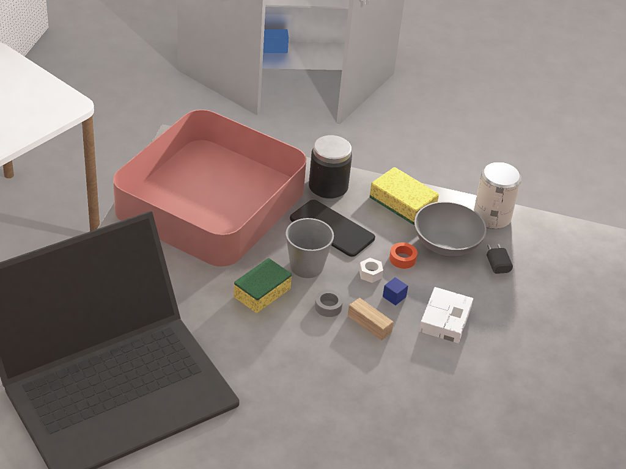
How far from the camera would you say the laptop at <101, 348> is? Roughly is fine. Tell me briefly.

It's about 6 feet away.

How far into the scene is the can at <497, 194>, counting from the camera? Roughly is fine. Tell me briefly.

Estimated at 7 feet.

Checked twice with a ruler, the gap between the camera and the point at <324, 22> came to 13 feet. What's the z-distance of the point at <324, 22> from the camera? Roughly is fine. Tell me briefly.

The stated value is 13 feet.

